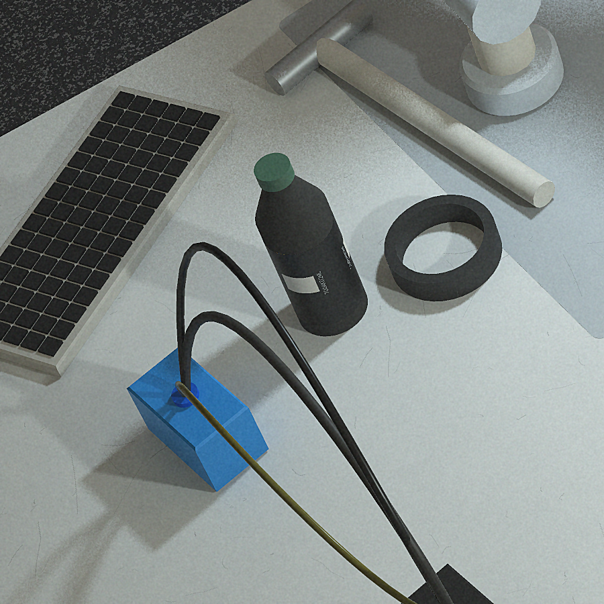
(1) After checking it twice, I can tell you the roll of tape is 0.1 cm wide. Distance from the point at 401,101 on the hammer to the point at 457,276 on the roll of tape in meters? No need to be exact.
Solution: approx 0.2 m
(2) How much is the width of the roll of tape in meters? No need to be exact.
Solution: Roughly 0.1 m. The 0.1 cm figure must have the wrong number or unit.
